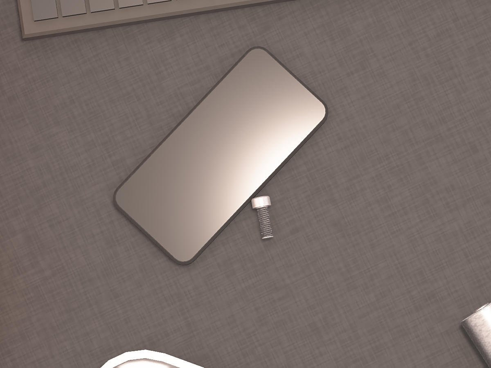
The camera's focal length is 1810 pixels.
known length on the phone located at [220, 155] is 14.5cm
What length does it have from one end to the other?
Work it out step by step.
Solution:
Real size ≈ 14.5 cm (as stated)
No estimate is needed, so the answer is 14.5 cm.
